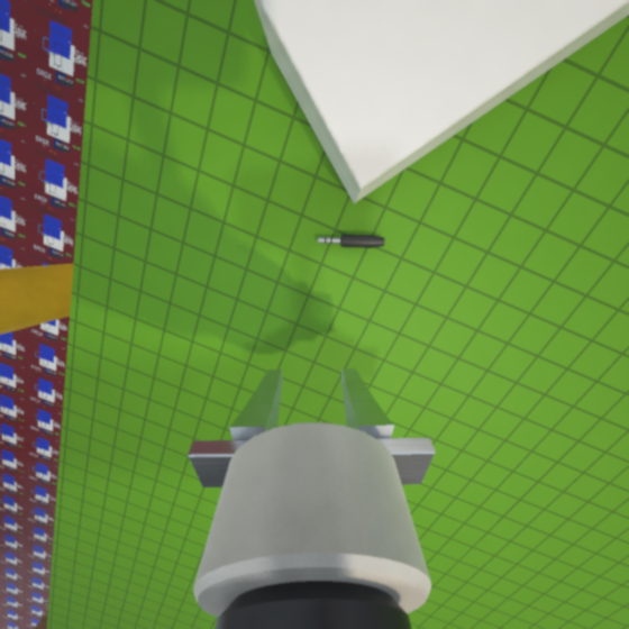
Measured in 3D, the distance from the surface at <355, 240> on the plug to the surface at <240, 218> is 0.072 meters.
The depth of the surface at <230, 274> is 0.155 meters.
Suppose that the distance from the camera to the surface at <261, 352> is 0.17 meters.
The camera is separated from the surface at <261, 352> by 0.17 meters.
